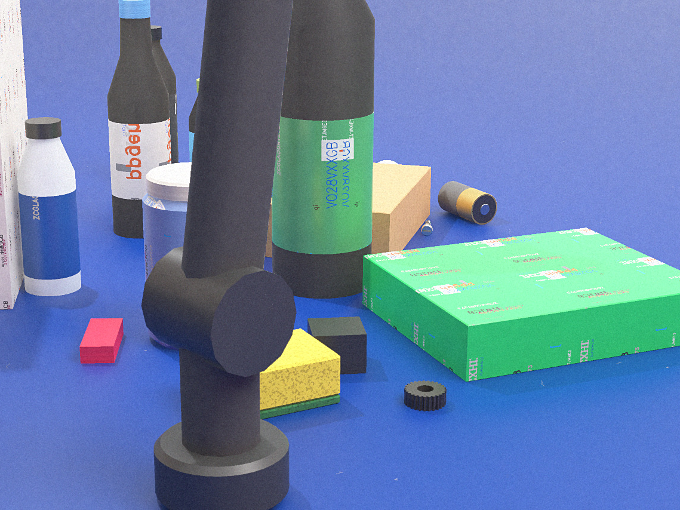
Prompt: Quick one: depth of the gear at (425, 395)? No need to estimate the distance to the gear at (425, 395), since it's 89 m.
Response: 89 m can't be right. It looks like about 88.6 centimetres.

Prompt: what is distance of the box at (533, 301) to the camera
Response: 97.1 centimetres

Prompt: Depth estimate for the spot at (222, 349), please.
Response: 70.2 centimetres

